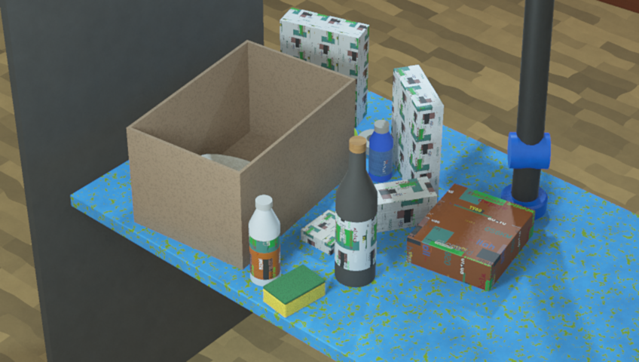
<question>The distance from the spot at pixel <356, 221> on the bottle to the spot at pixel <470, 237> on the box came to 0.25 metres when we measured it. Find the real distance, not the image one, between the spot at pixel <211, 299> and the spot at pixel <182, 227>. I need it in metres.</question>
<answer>0.93 metres</answer>
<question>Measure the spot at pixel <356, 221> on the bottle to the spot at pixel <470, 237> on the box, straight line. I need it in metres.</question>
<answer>0.25 metres</answer>
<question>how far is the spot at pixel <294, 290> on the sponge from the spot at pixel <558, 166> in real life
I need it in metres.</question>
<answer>1.93 metres</answer>
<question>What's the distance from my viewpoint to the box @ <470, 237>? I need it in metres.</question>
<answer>2.95 metres</answer>
